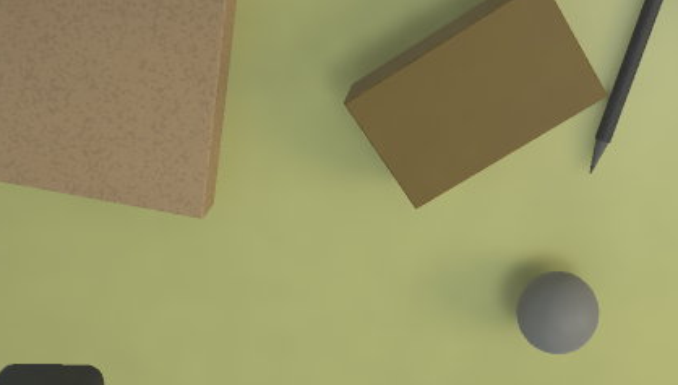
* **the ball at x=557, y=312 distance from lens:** 0.364 m
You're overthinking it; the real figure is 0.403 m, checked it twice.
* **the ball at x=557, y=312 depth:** 0.403 m
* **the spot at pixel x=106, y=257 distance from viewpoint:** 0.466 m
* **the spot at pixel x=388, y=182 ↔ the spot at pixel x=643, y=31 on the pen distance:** 0.149 m
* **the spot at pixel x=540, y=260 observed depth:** 0.439 m
